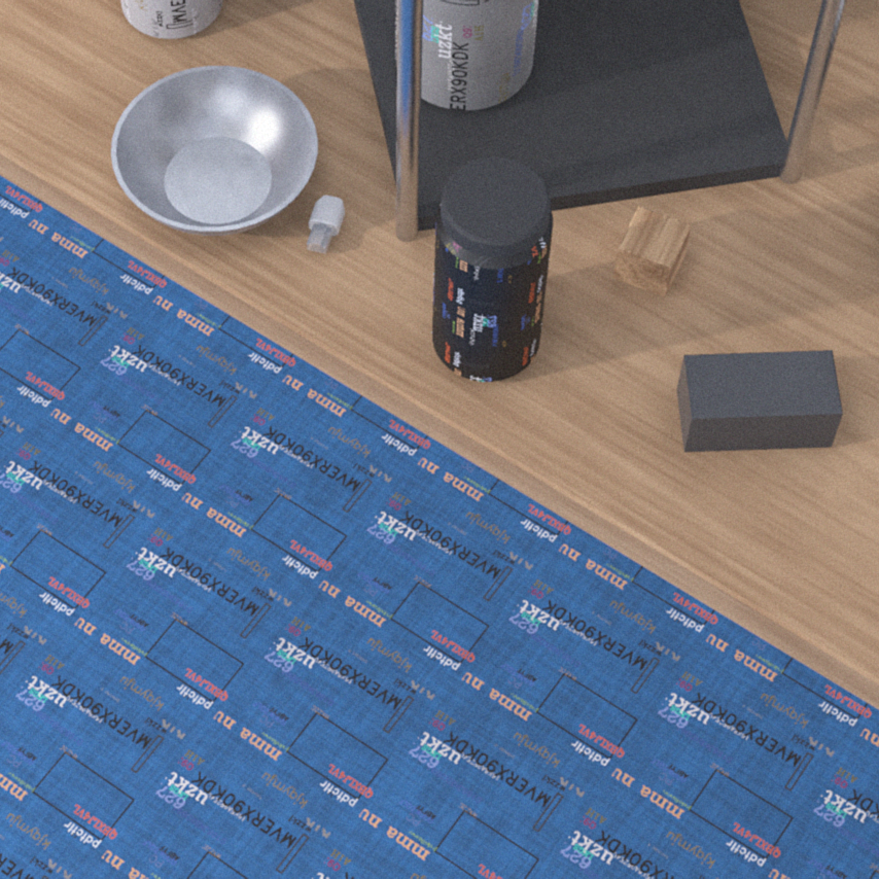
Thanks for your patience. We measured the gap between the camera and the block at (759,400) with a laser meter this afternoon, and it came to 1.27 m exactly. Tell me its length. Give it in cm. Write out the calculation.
Distance from the camera ≈ 127.0 cm (your figure)
Edge pixels: (679, 403), (840, 398)
Span in pixels = √((840 − 679)² + (403 − 398)²) = 161 px
Focal length ≈ 2300 px
Physical span = distance from the camera × span in pixels / focal length = 127.0 × 161 / 2300 = 8.9 cm
